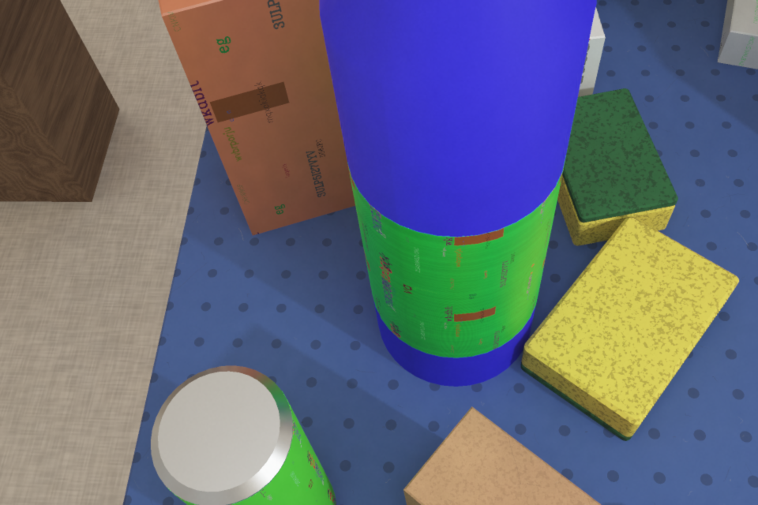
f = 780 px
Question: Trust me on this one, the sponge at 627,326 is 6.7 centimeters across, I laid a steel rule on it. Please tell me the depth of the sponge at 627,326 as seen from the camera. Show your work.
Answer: True span ≈ 6.7 cm (your figure)
Endpoints: (573, 284), (684, 361)
Apparent span = √((684 - 573)² + (361 - 284)²) = 135 px
Distance from the camera = focal length × true span / apparent span = 780 × 6.7 / 135 = 38.7 cm
